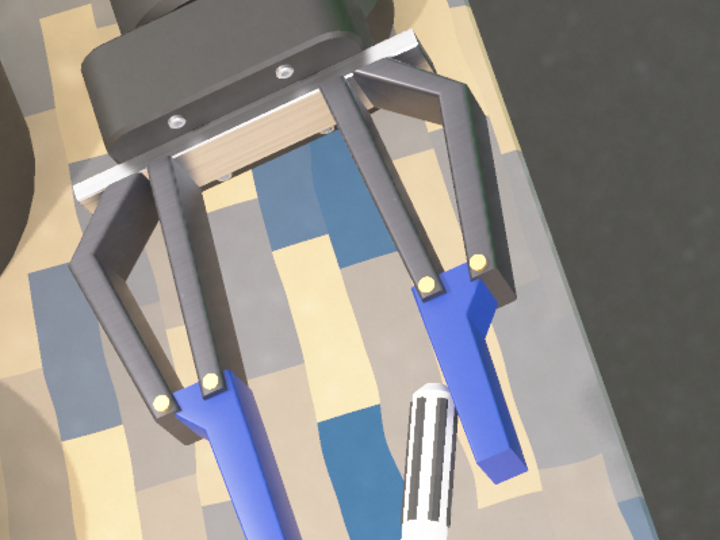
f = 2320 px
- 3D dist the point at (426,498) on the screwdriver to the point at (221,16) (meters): 0.15
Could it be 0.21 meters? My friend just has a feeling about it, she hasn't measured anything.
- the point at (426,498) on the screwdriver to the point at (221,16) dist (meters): 0.15
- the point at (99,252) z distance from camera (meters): 0.66
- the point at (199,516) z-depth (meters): 0.88
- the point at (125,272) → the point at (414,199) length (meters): 0.29
